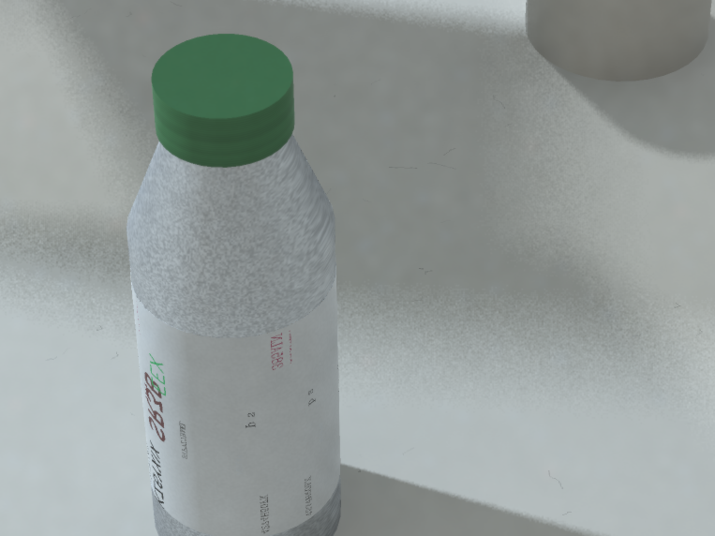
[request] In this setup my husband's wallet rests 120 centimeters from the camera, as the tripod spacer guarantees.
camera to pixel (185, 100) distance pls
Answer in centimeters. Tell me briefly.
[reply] Depth: 50.5 centimeters.
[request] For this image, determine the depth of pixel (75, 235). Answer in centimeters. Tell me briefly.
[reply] Roughly 68 centimeters from the viewpoint.
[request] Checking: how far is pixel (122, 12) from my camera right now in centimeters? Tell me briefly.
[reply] 76.1 centimeters or so.
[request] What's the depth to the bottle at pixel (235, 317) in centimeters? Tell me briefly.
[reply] 52.6 centimeters from the camera.
